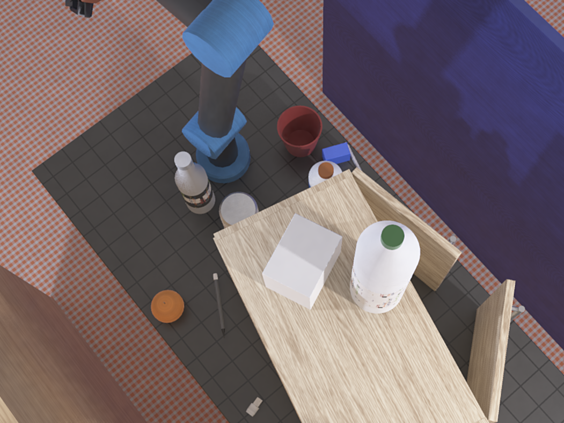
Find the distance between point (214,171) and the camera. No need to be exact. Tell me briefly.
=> It's about 1.7 m away.
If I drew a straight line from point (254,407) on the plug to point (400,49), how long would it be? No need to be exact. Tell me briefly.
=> Just about 0.9 m.
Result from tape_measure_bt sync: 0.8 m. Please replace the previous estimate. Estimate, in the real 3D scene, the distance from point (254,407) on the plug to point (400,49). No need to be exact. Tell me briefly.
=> Straight line: 0.8 m.
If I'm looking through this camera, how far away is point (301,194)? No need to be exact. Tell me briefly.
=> Depth: 1.3 m.
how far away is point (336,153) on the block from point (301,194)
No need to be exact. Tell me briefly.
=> It comes to 0.3 m.
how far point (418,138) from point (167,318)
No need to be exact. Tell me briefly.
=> 0.8 m
